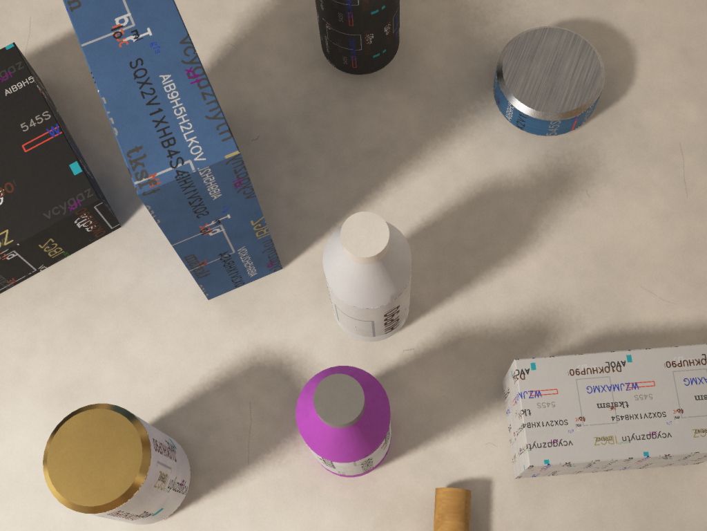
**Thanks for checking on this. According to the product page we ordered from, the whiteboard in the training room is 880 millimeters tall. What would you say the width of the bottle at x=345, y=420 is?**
58 millimeters

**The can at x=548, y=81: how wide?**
82 millimeters

